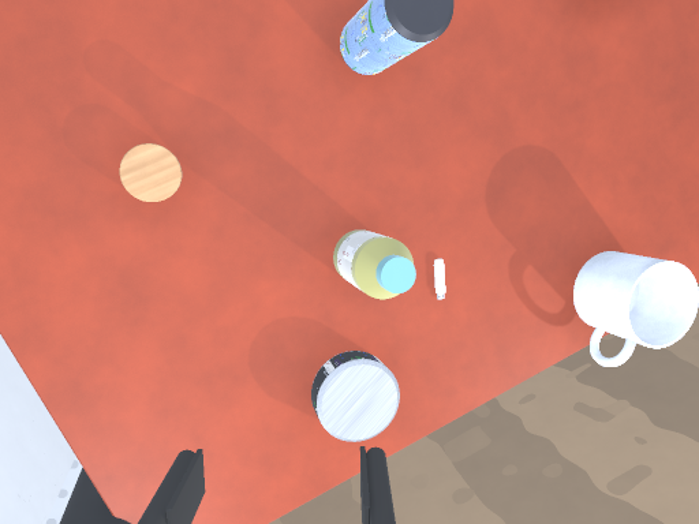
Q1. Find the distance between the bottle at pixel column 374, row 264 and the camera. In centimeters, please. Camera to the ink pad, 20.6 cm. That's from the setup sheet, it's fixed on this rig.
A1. 43.7

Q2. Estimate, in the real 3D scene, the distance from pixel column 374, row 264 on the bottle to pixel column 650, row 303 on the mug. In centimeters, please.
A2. 36.9

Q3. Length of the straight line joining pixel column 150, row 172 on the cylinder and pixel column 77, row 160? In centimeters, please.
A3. 6.5

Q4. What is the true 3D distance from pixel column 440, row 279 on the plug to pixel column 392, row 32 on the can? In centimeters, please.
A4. 25.7

